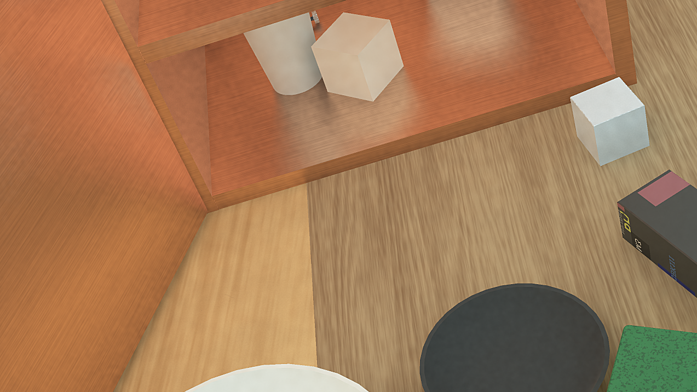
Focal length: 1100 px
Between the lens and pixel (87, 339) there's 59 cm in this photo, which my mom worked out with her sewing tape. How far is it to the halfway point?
29.5 cm.
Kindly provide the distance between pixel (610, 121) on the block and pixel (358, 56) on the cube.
16.9 cm.
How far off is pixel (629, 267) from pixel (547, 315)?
5.6 cm.
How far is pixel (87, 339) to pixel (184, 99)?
18.1 cm.
